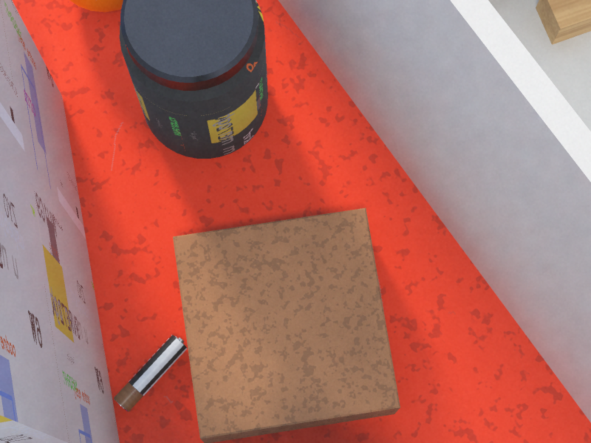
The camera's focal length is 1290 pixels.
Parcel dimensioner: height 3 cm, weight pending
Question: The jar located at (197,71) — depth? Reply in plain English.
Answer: It's roughly 57 cm from the lens.

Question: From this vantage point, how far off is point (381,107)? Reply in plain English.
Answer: Around 65 cm.

